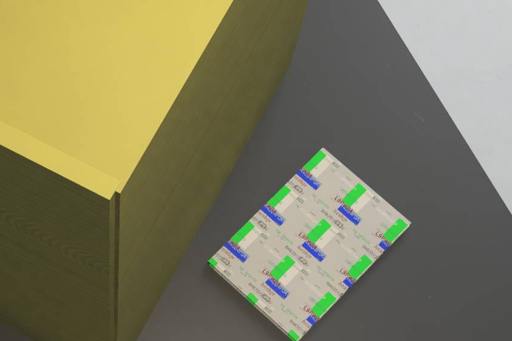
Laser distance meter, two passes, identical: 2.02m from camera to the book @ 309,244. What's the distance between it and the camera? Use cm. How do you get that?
Distance ≈ 202.0 cm (as stated)
There's nothing to calculate: the depth is 202.0 cm.
